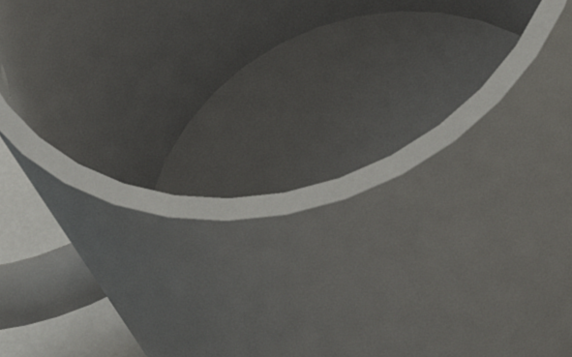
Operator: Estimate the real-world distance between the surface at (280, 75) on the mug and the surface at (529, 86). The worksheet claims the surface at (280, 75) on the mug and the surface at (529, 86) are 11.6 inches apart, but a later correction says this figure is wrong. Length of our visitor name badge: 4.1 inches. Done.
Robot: 4.6 inches
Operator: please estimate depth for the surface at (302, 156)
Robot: 16.9 inches
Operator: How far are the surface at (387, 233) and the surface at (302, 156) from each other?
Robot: 3.9 inches
